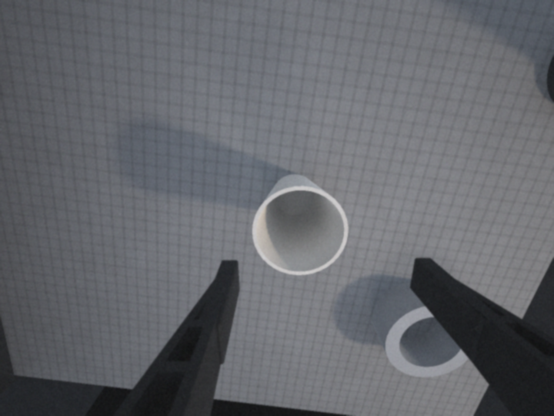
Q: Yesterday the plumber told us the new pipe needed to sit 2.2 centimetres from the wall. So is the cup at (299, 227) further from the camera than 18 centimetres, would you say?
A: yes
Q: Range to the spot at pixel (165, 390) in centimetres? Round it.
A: 5
